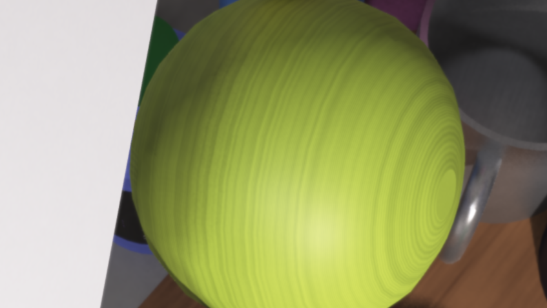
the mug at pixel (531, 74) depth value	57.8 centimetres
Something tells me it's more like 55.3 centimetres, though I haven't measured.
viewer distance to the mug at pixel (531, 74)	57.8 centimetres
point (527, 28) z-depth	56.3 centimetres
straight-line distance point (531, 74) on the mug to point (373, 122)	34.2 centimetres
